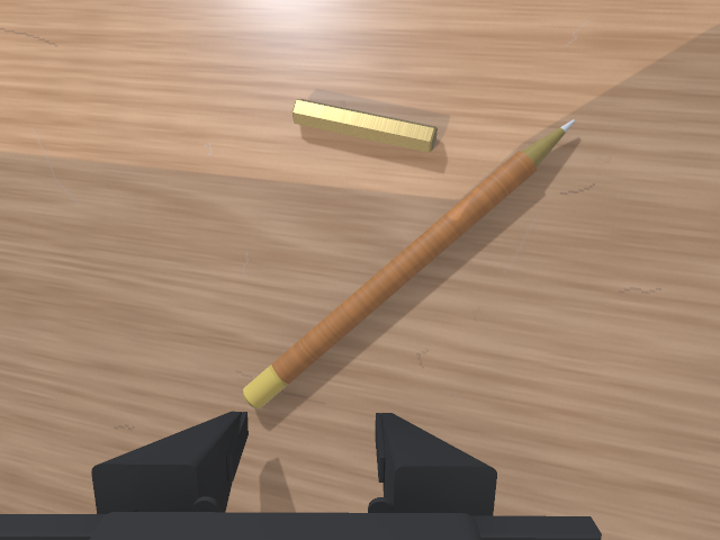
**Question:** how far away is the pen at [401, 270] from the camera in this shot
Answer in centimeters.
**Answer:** 15.3 cm or so.

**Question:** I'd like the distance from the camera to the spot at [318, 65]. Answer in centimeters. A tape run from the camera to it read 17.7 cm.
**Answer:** The camera is 17.7 cm from the spot at [318, 65].

